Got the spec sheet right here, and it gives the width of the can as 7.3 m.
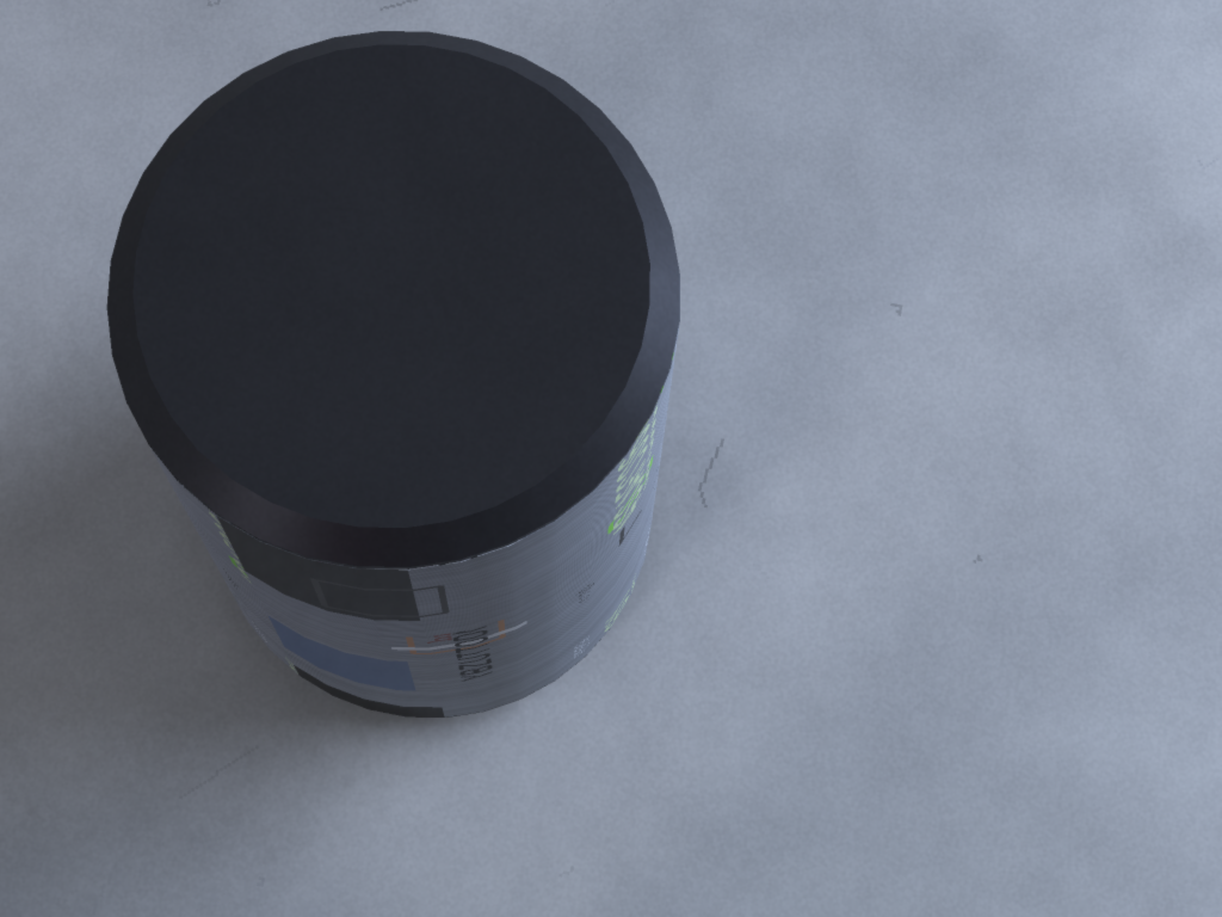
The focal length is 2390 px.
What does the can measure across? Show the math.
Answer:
7.3 m can't be right, so I'll go by the picture.
Distance from the camera ≈ 31.0 cm
Opposite edges: (179, 500), (669, 225)
Size in pixels = √((669 − 179)² + (500 − 225)²) = 562 px
Real size = distance from the camera × size in pixels ÷ focal length = 31.0 × 562 ÷ 2390 = 7.3 cm
